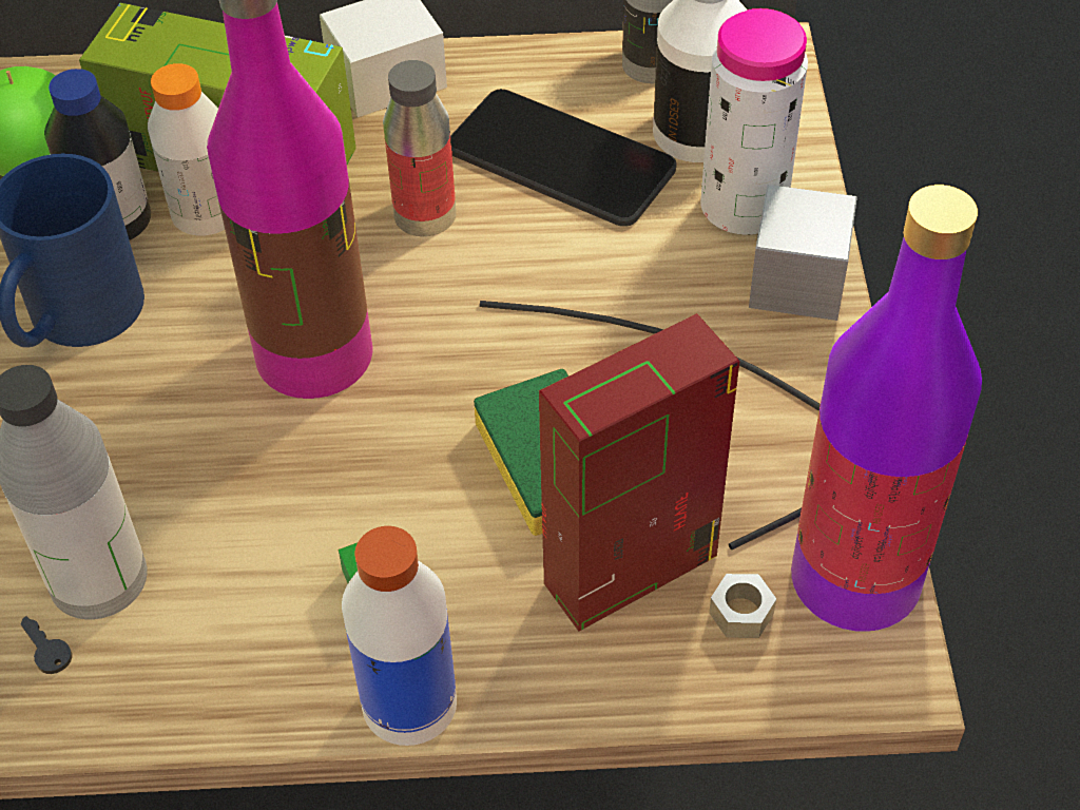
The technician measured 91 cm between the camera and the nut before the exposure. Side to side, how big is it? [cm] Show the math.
Distance ≈ 91.0 cm (your figure)
Edge pixels: (710, 605), (774, 605)
Apparent size = 774 - 710 = 64 px
Focal length ≈ 1720 px
True size = distance * apparent size / focal length = 91.0 * 64 / 1720 = 3.4 cm
